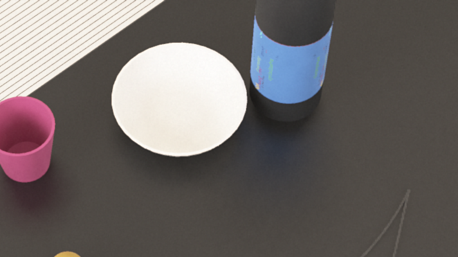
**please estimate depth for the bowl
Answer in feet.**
5.5 feet

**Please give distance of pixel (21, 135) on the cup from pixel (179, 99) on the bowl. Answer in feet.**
0.6 feet

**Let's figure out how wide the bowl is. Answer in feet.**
0.5 feet

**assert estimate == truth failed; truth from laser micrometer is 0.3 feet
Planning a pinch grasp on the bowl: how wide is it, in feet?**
0.3 feet

